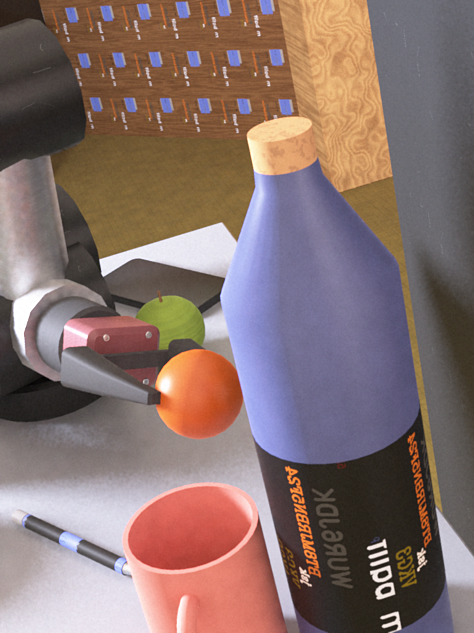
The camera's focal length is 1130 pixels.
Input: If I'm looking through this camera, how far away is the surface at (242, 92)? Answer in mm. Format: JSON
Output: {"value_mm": 4055}
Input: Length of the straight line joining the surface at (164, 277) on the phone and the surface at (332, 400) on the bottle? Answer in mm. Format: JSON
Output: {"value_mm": 604}
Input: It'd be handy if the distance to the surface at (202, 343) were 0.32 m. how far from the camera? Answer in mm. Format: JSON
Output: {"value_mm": 975}
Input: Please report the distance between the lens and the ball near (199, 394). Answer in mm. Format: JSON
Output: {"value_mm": 694}
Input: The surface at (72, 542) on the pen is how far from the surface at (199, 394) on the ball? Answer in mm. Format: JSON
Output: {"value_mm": 162}
